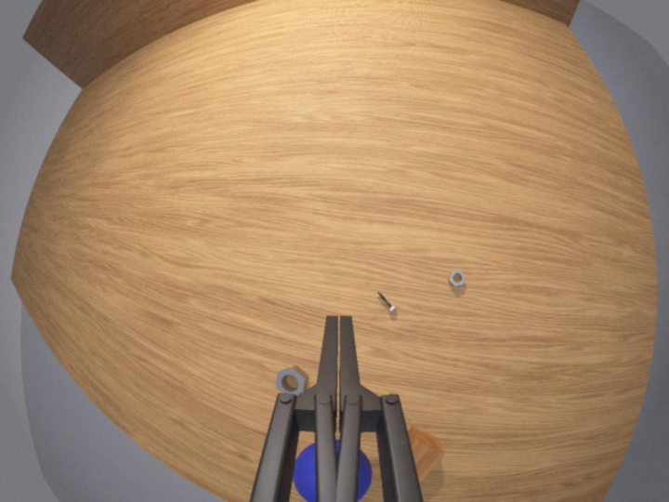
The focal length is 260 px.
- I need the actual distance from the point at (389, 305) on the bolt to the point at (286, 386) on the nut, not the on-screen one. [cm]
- 11.9 centimetres.
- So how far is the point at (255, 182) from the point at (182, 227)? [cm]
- 11 centimetres.
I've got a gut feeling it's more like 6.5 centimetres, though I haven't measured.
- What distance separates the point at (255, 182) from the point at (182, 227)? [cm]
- 11 centimetres.
